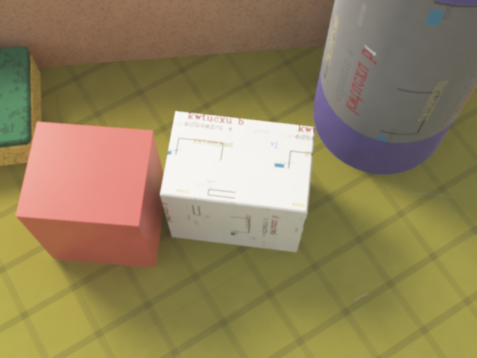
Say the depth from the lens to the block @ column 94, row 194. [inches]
The block @ column 94, row 194 sits about 11.8 inches away.
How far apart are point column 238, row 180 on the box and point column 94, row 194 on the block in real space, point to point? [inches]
I get 2.5 inches.
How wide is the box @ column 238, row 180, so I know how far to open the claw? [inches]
Around 2.6 inches across.
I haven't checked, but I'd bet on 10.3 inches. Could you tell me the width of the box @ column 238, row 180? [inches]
Something like 2.6 inches.
